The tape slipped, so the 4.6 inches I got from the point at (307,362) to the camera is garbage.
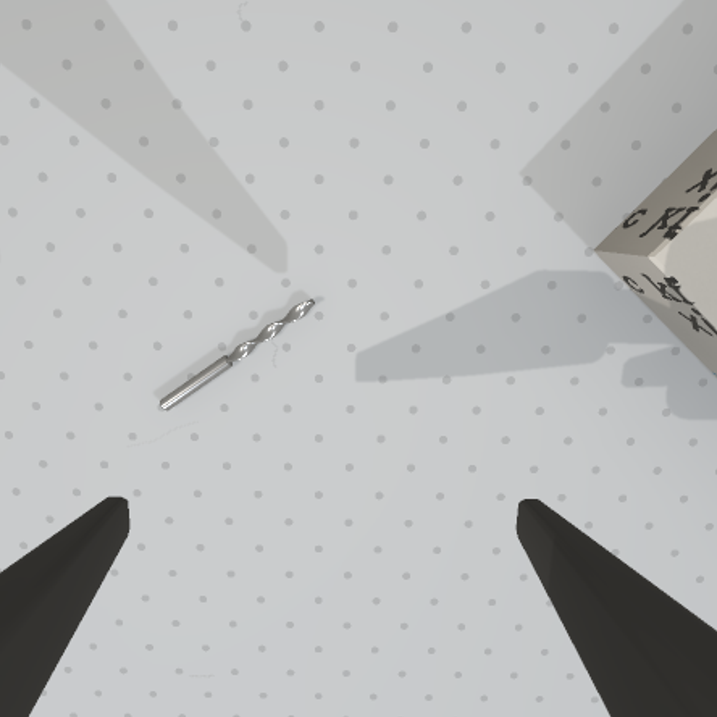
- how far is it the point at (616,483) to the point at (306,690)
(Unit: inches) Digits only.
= 4.7
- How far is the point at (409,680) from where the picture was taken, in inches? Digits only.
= 7
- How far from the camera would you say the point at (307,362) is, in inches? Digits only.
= 5.9
